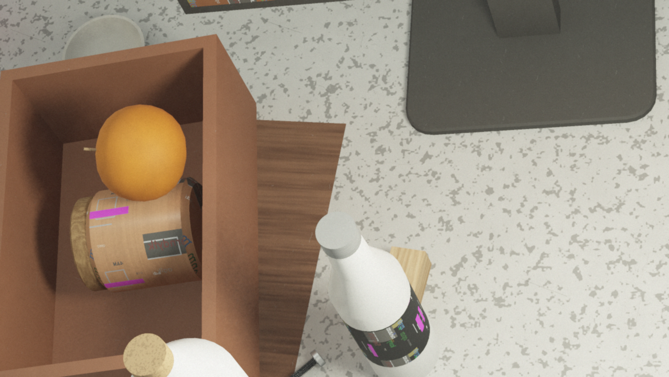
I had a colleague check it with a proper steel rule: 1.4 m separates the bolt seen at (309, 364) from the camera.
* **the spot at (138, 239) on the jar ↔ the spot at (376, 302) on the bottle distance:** 0.25 m
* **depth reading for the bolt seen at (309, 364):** 1.4 m
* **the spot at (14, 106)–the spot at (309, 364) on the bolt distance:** 0.34 m
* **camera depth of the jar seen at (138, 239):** 1.41 m
